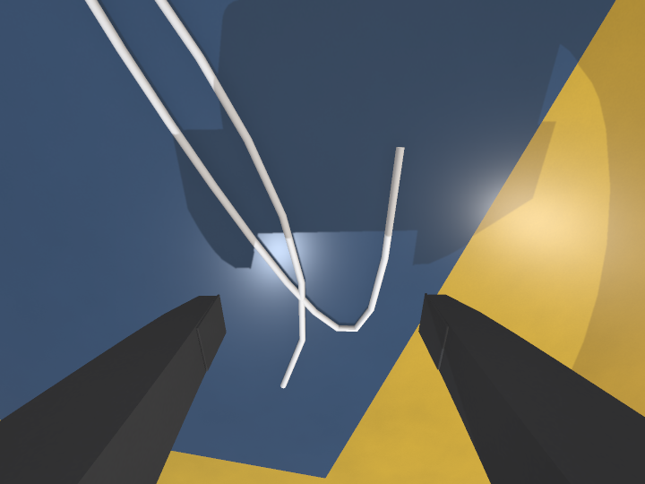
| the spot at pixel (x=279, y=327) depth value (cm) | 14 |
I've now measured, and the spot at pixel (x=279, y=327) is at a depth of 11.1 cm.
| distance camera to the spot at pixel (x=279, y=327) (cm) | 11.1 |
